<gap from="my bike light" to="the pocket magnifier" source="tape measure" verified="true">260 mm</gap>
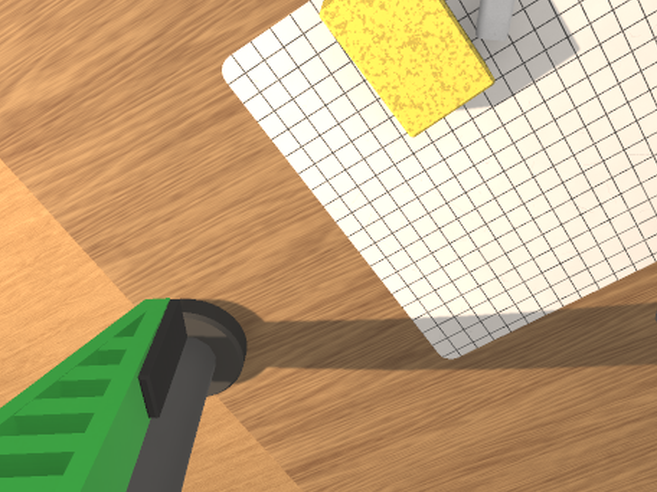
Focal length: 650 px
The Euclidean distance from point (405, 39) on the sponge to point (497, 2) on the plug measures 64 mm.
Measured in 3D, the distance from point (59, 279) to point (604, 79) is 1517 mm.
